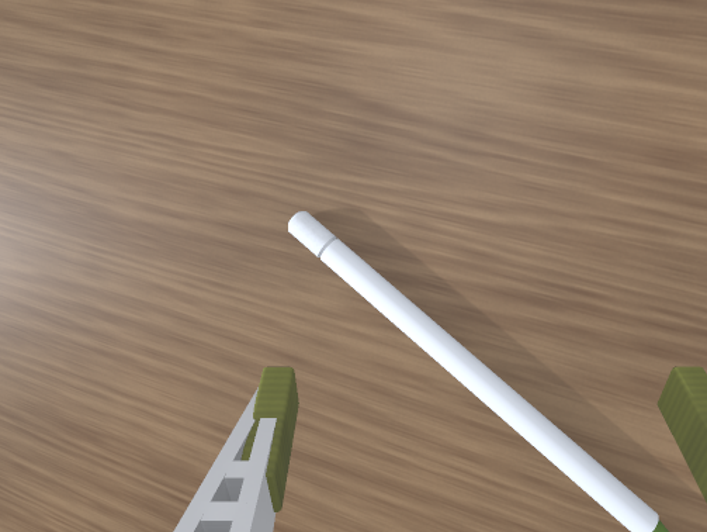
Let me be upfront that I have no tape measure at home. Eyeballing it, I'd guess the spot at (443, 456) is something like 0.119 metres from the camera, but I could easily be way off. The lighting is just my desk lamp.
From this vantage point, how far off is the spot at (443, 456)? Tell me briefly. The spot at (443, 456) sits about 0.158 metres away.
